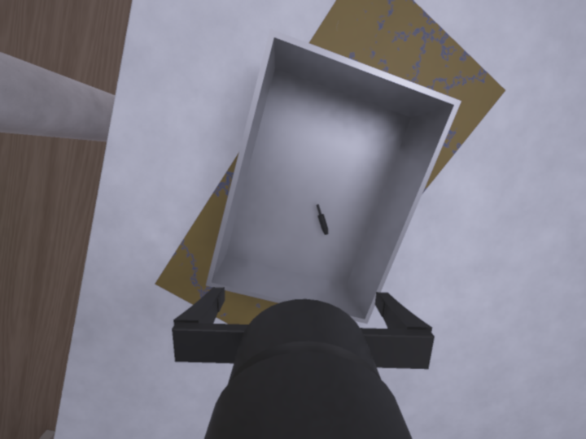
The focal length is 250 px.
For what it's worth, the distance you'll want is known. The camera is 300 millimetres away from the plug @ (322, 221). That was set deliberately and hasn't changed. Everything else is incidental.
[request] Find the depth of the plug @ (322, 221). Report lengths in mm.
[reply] 300 millimetres.
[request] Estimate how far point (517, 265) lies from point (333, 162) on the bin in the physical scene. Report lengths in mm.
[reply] 294 millimetres.
